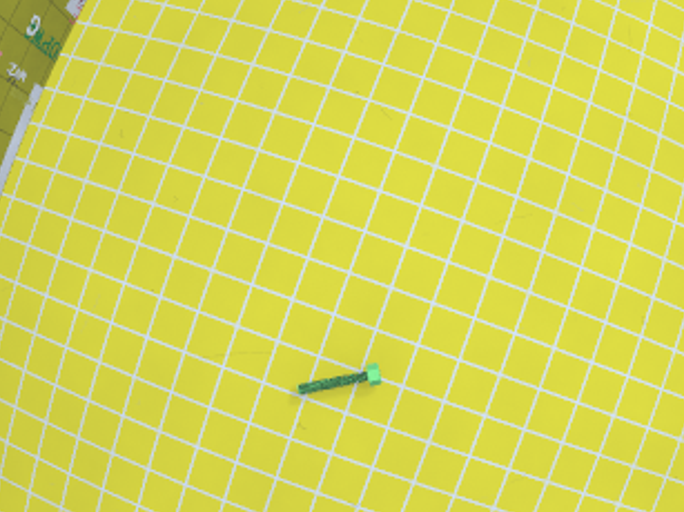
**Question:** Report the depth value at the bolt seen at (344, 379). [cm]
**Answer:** The bolt seen at (344, 379) sits about 24.6 cm away.

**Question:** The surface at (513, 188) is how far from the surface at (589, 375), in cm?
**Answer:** 8.7 cm or so.

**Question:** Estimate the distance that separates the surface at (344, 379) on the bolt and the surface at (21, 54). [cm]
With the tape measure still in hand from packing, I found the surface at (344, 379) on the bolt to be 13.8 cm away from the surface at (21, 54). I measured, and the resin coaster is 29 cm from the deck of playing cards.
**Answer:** I get 13.8 cm.

